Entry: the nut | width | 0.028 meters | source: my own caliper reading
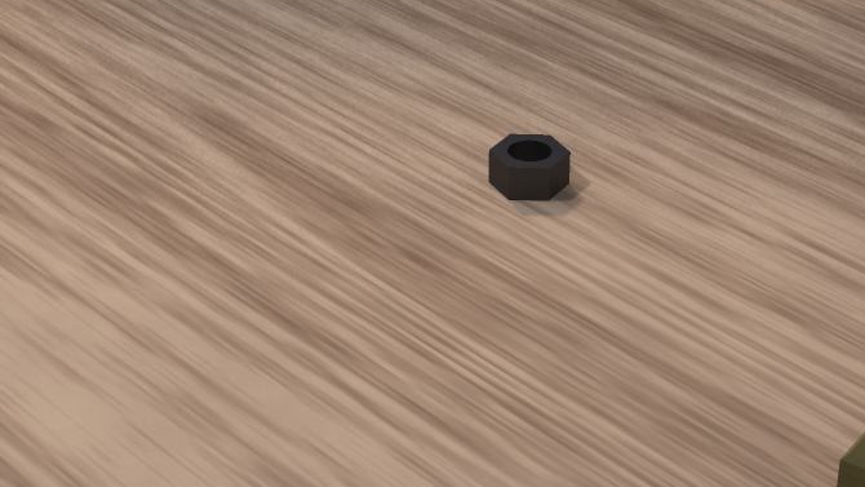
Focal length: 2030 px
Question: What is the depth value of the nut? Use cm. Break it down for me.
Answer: Actual size = 2.8 cm (your figure)
Endpoints: (490, 165), (569, 168)
Size in pixels = sqrt((569 - 490)^2 + (168 - 165)^2) = 79 px
Distance from the camera = focal length * actual size / size in pixels = 2030 * 2.8 / 79 = 71.9 cm
